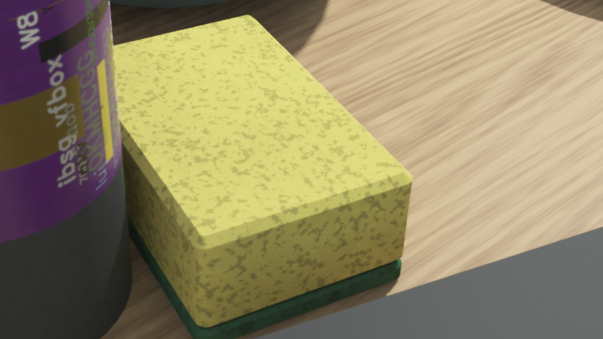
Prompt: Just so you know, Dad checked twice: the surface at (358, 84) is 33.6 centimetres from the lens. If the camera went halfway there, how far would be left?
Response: 16.8 centimetres

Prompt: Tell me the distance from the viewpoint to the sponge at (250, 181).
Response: 23.9 centimetres

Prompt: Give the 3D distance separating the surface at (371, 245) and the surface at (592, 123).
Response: 10.8 centimetres

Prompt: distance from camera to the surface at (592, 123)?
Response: 32.3 centimetres

